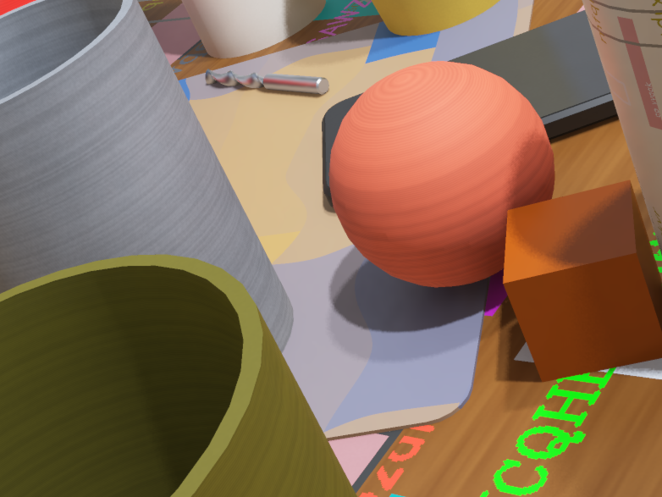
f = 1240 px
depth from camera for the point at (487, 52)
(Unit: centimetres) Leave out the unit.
43.3
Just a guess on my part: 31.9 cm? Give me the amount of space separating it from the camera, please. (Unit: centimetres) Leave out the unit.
43.3
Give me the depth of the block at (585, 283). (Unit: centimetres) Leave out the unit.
27.6
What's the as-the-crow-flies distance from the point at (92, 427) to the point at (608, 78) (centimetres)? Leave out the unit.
12.5
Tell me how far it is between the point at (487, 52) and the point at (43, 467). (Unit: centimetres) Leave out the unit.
25.2
